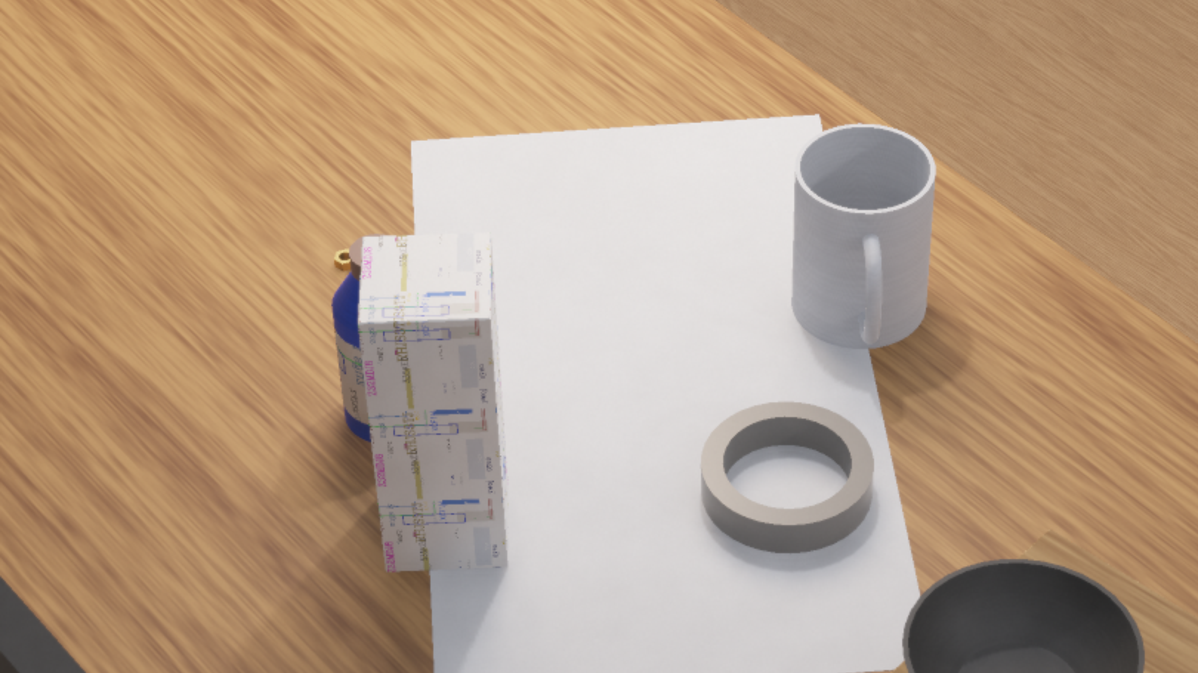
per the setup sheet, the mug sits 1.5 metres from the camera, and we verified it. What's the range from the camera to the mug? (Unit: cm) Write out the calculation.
Depth = 150.0 cm (given)
So the depth is 150.0 cm.
